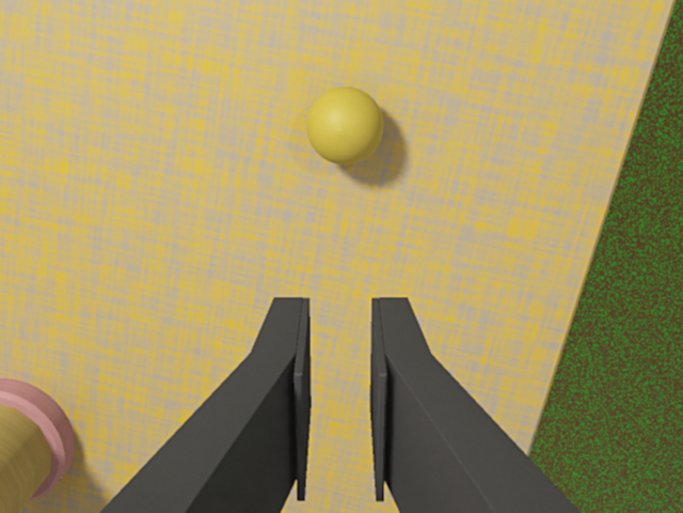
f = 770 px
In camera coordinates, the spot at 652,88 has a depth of 121.1 centimetres.
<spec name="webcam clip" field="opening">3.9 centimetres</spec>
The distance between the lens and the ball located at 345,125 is 40.8 centimetres.
